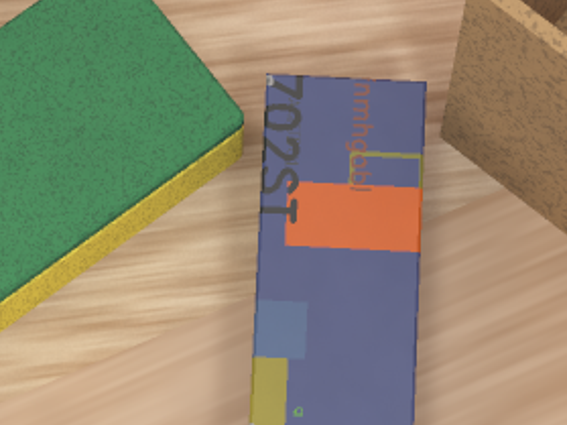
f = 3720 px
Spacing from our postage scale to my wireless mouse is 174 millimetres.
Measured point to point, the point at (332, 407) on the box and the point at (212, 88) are 97 millimetres apart.
